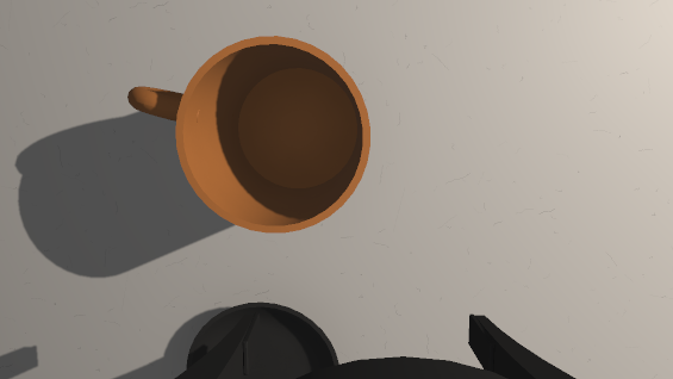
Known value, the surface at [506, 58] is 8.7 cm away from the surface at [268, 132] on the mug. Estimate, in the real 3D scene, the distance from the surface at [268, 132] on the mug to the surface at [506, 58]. 8.7 cm
